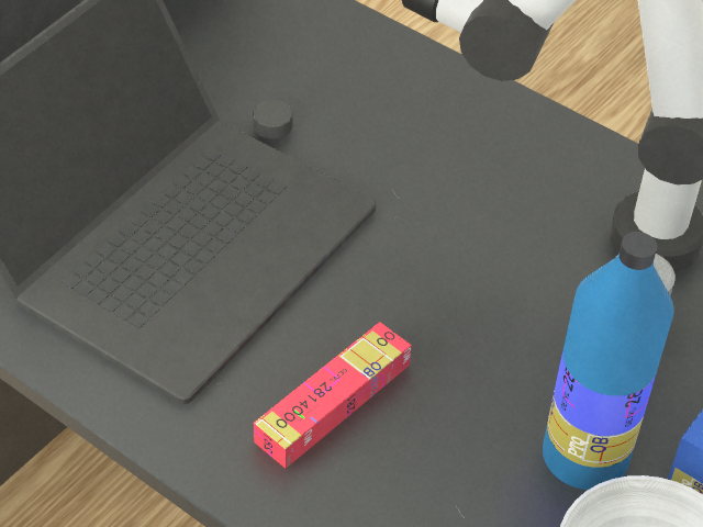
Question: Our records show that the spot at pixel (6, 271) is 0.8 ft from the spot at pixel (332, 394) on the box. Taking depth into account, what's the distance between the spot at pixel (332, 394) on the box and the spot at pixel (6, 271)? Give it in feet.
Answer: 0.8 ft.

